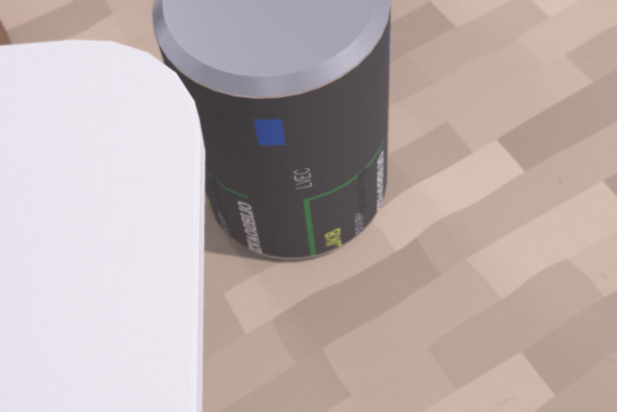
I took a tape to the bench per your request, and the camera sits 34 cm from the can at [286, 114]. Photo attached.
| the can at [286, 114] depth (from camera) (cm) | 34 |
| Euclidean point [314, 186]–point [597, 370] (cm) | 16 |
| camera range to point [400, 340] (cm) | 42 |
